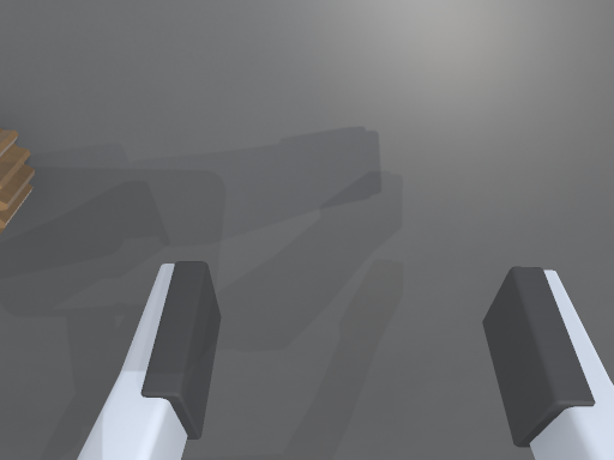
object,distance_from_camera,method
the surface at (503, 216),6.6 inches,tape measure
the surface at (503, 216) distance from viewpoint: 6.6 inches.
